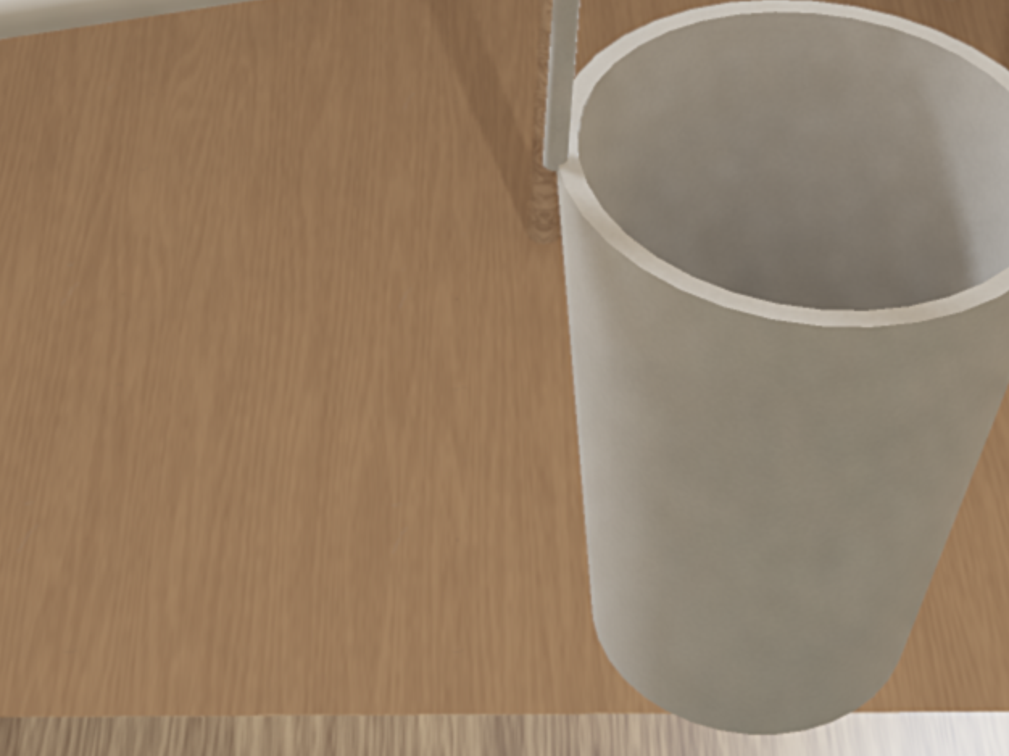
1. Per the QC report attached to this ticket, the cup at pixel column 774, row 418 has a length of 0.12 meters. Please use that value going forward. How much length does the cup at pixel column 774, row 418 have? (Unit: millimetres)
120mm.
